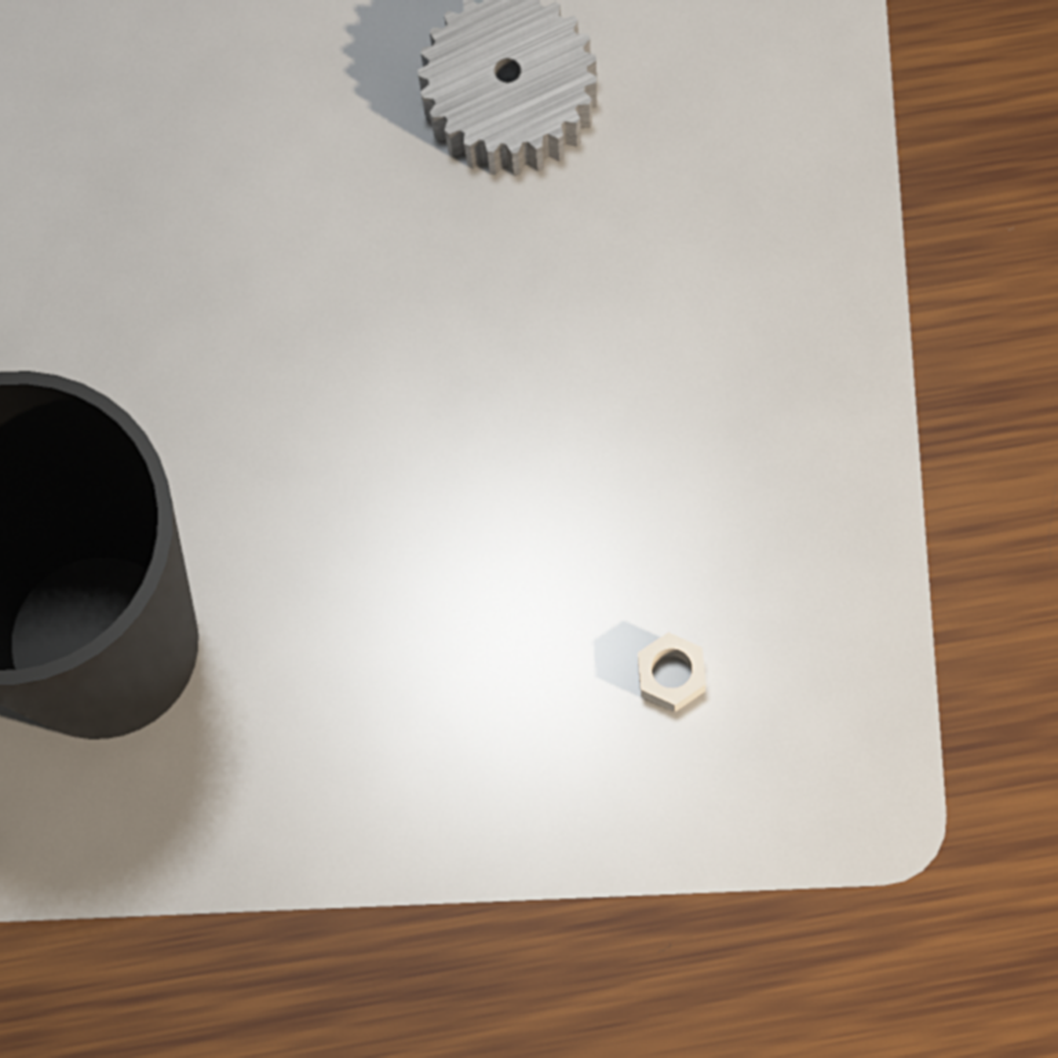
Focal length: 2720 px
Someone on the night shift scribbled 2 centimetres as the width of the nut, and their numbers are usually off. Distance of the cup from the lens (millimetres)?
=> 674
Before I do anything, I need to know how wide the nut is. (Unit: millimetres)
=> 16
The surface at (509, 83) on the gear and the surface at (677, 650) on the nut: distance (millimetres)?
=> 156
